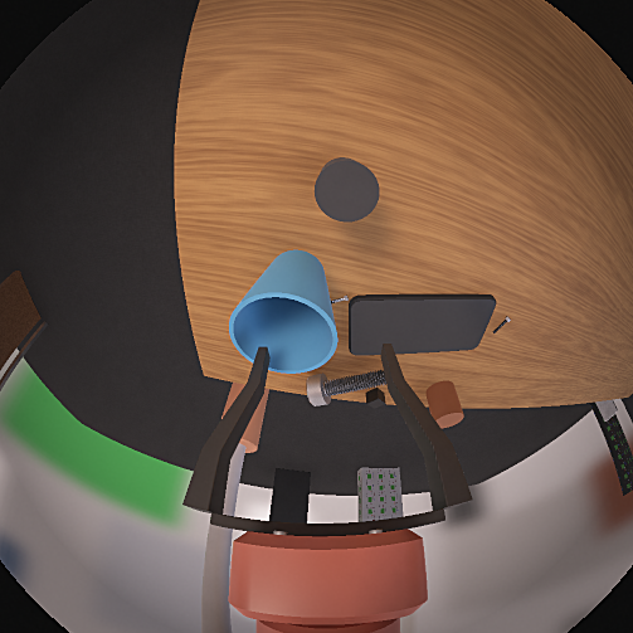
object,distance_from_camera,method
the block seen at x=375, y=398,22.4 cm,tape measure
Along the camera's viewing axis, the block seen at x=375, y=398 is 22.4 cm out.
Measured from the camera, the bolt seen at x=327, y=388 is 20.7 cm away.
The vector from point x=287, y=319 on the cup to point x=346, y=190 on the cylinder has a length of 8.8 cm.
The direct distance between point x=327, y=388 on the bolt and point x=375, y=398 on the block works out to 5.3 cm.
